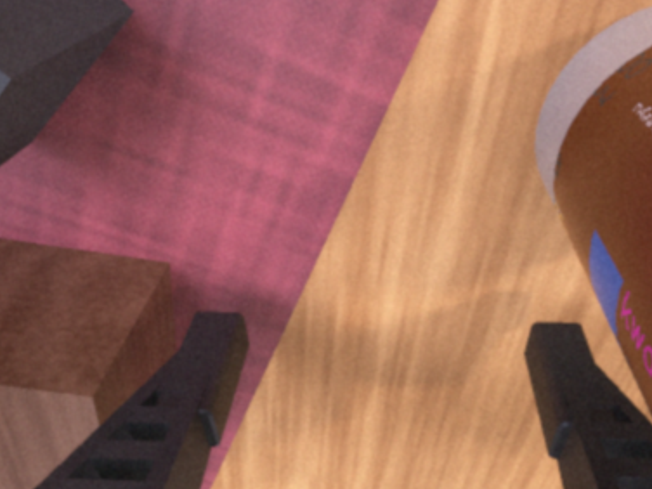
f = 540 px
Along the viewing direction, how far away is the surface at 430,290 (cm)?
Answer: 12.2 cm.
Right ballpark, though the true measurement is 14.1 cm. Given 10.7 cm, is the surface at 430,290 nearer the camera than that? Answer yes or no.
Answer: No.
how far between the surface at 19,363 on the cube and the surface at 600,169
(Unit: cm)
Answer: 11.4 cm.
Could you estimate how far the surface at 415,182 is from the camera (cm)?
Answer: 12.3 cm.
